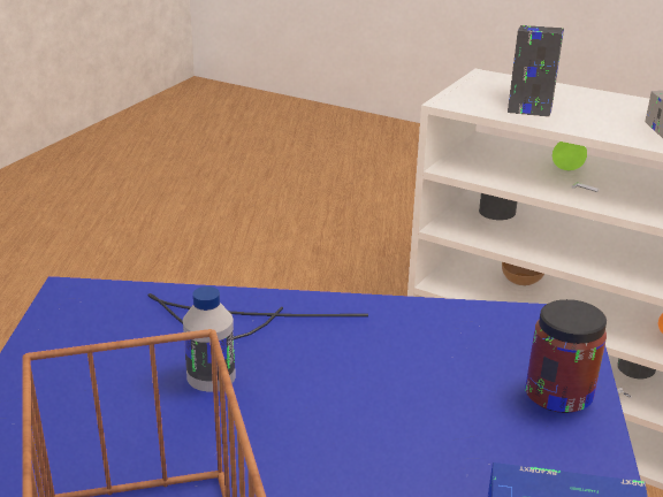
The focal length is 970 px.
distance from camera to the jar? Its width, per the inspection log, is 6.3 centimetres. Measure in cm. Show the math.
Physical span ≈ 6.3 cm (given)
Edge pixels: (531, 349), (600, 362)
Span in the image = √((600 - 531)² + (362 - 349)²) = 70 px
Depth = focal length · physical span / span in the image = 970 · 6.3 / 70 = 87.3 cm
